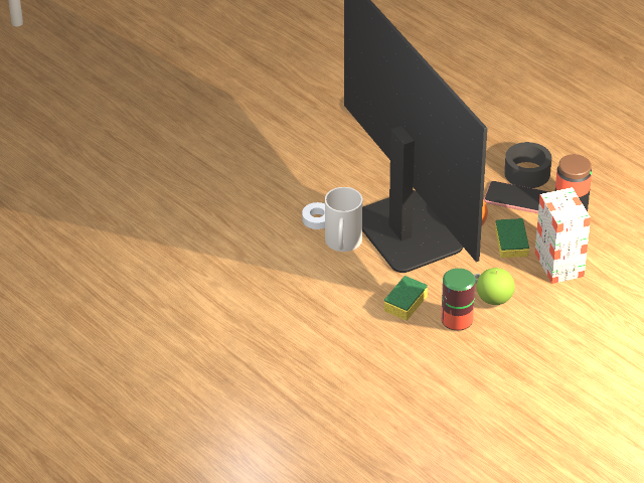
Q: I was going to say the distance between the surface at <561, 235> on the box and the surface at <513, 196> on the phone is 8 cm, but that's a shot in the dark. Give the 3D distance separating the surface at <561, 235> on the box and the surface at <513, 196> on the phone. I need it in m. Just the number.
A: 0.3
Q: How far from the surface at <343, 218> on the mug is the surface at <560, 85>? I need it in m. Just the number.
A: 0.77
